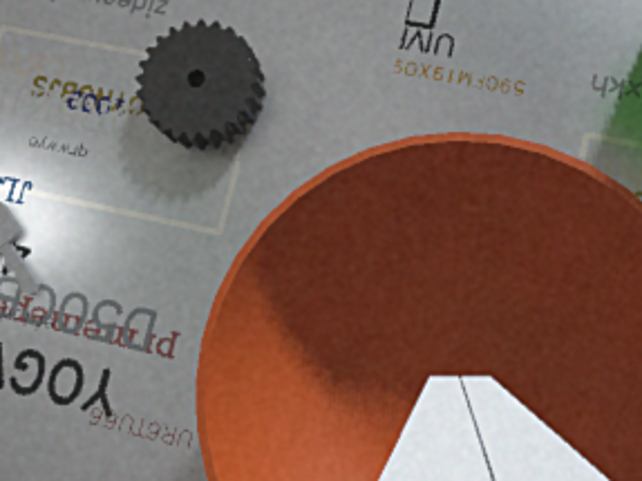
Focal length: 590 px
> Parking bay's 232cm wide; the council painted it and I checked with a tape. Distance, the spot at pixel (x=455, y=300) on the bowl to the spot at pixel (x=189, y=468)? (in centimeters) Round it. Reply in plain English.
Straight-line distance, the spot at pixel (x=455, y=300) on the bowl to the spot at pixel (x=189, y=468): 13cm.
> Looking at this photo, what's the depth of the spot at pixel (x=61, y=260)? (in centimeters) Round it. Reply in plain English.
Relative to the camera, the spot at pixel (x=61, y=260) sits at a depth of 26cm.
